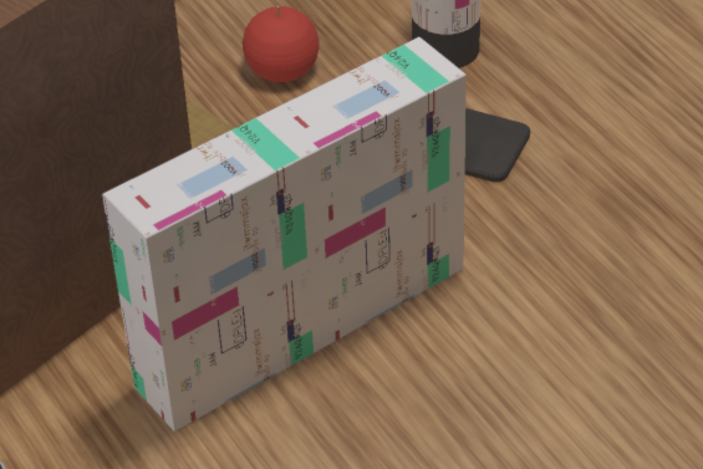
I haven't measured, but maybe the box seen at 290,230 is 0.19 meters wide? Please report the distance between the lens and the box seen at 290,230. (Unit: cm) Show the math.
True size ≈ 28.2 cm
Edge pixels: (123, 320), (464, 150)
Size in pixels = √((464 - 123)² + (320 - 150)²) = 381 px
Focal length ≈ 2010 px
Depth = focal length × true size / size in pixels = 2010 × 28.2 / 381 = 148.8 cm
